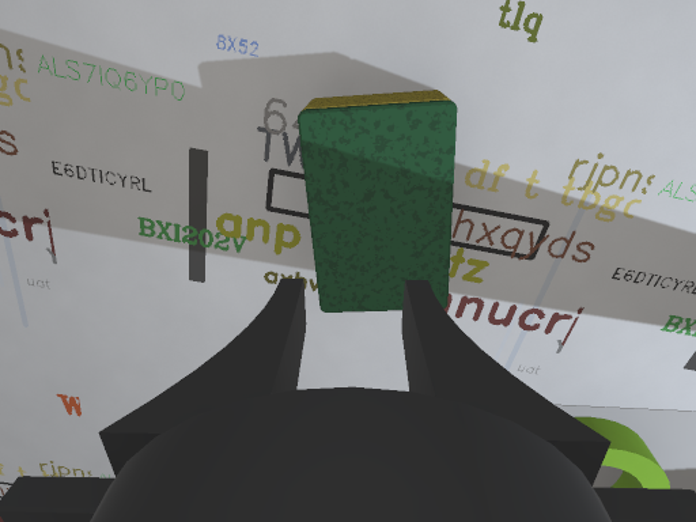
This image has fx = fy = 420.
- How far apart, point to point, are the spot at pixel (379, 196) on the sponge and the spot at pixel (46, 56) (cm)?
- 16.3 centimetres.
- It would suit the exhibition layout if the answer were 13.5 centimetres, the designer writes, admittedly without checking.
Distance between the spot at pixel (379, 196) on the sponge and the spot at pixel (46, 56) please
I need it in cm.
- 16.3 centimetres.
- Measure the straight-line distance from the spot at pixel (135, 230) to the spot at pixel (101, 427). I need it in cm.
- 16.7 centimetres.
